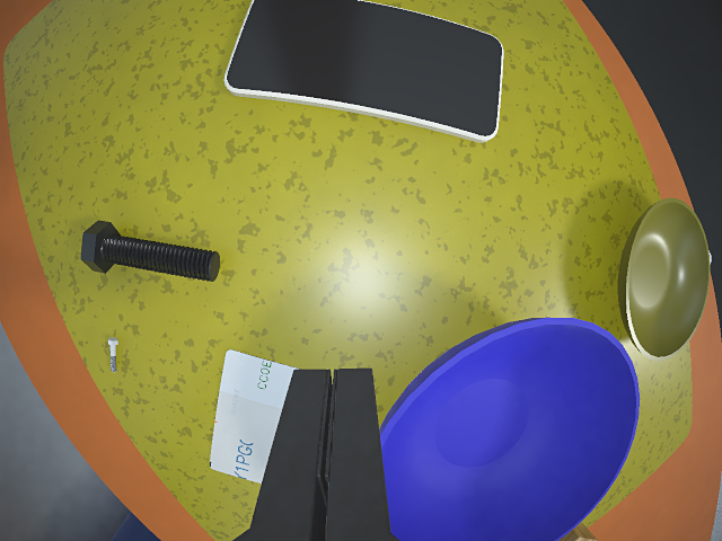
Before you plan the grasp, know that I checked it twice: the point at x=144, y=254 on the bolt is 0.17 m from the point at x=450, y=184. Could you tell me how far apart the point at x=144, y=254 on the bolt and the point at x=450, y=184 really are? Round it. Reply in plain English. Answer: The 3D distance between the point at x=144, y=254 on the bolt and the point at x=450, y=184 comes to 0.17 m.
